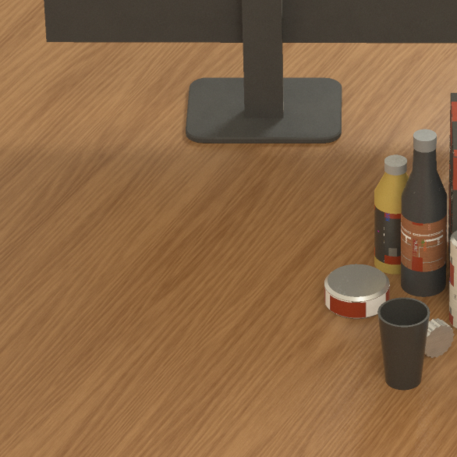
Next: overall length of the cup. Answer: About 0.4 feet
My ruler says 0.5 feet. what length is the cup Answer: 0.5 feet
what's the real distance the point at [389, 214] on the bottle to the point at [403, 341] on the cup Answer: About 1.2 feet
